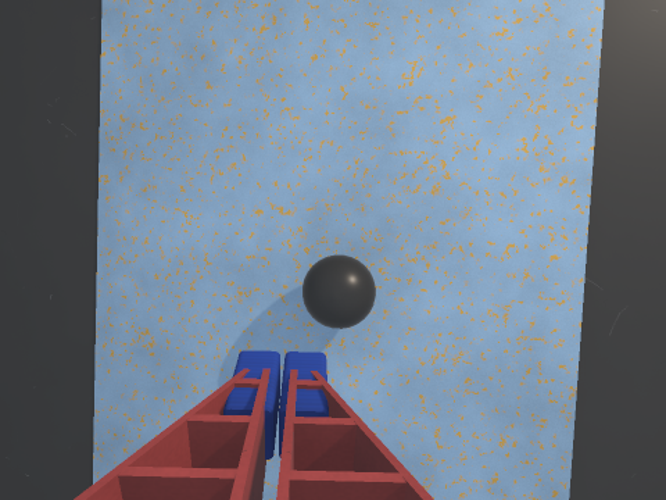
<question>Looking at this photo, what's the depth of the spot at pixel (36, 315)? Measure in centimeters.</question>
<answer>approximately 30 cm</answer>
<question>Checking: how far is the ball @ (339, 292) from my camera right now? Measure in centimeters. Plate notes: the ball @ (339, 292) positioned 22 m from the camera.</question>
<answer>About 22 cm, going by the photo. Is 22 m a typo?</answer>
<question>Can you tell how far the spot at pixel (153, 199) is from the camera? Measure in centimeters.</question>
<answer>approximately 28 cm</answer>
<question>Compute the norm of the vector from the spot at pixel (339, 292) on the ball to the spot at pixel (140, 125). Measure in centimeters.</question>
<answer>approximately 18 cm</answer>
